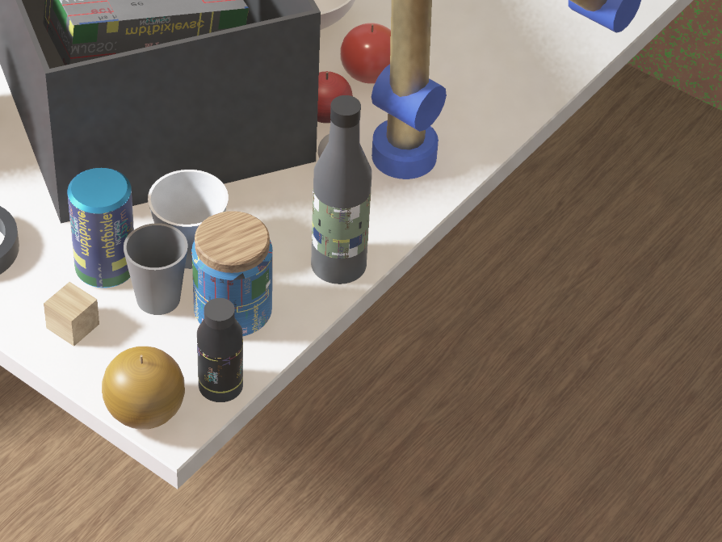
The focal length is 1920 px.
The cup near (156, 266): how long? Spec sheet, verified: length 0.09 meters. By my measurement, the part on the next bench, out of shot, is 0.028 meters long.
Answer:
0.09 meters
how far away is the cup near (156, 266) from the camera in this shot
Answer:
around 1.94 meters
